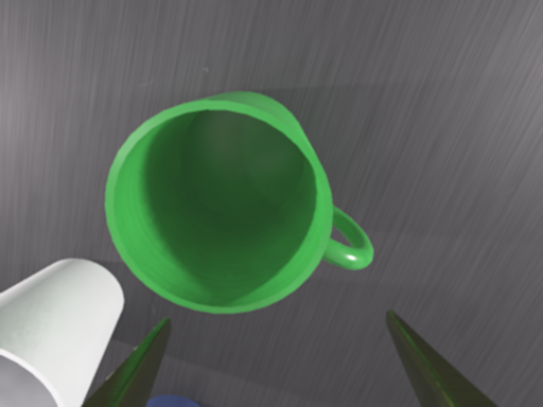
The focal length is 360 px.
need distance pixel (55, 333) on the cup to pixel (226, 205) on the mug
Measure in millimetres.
120 millimeters
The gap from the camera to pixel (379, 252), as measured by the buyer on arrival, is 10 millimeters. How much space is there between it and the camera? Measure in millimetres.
I think there's been a mix-up: it looks like 256 millimeters, not 10 millimeters.
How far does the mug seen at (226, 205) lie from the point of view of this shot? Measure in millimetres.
241 millimeters
